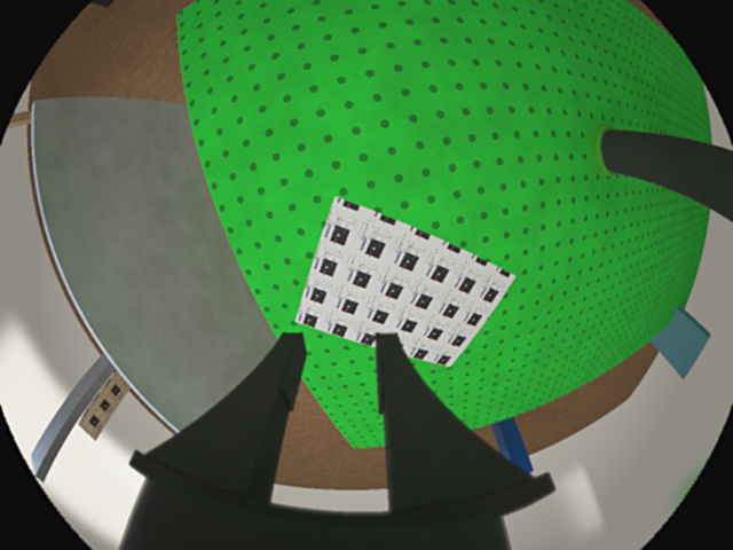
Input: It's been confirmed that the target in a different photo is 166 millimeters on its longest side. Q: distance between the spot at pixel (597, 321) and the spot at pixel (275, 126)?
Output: The vector from the spot at pixel (597, 321) to the spot at pixel (275, 126) has a length of 739 millimeters.
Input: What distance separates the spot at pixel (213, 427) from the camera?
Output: In camera coordinates, the spot at pixel (213, 427) has a depth of 44 millimeters.
